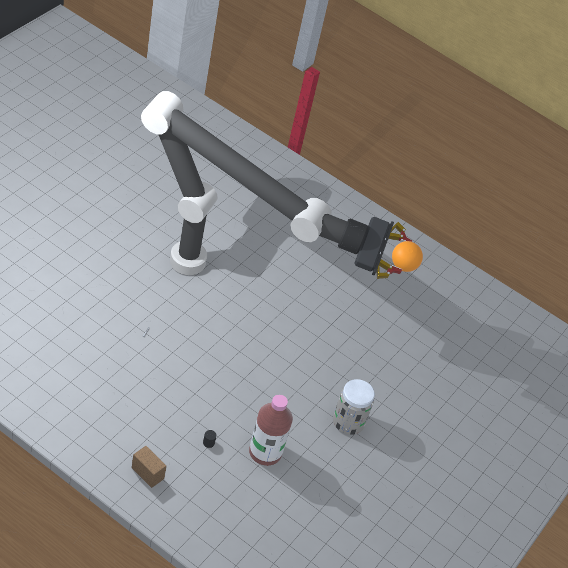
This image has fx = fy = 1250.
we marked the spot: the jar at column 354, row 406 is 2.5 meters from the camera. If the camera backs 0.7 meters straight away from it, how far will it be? It works out to 3.2 meters.
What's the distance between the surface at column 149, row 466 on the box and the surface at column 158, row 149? It comes to 0.9 meters.
